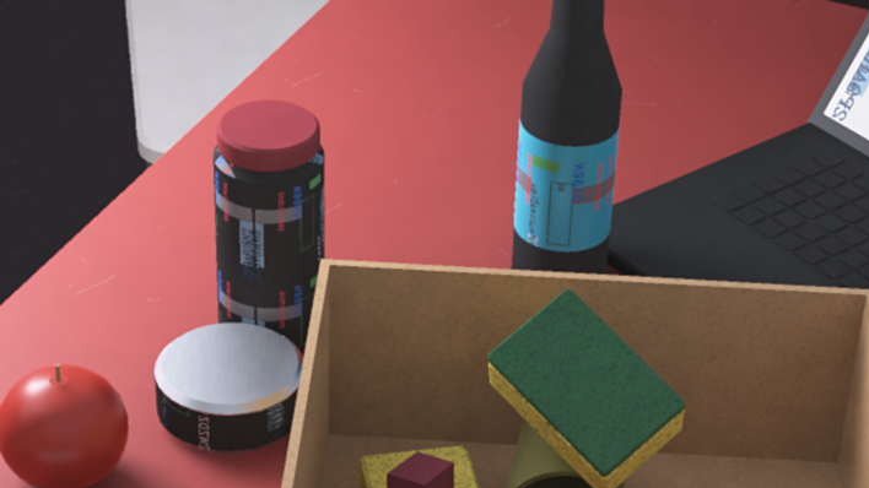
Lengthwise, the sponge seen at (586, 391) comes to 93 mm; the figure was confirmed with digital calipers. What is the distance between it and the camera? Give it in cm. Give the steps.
Real size ≈ 9.3 cm (given)
Edge pixels: (521, 326), (650, 455)
Size in pixels = √((650 - 521)² + (455 - 326)²) = 182 px
Focal length ≈ 2240 px
Distance = focal length × real size / size in pixels = 2240 × 9.3 / 182 = 114.5 cm
